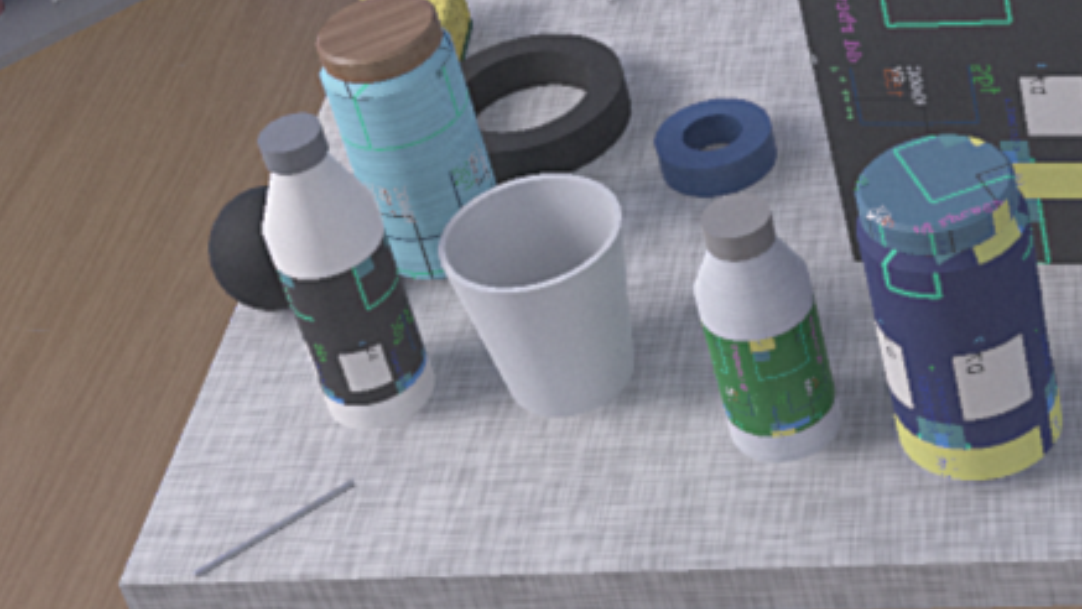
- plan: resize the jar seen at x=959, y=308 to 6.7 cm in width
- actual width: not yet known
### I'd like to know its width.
6.6 cm

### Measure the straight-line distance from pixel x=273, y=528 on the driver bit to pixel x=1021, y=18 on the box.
40.7 cm

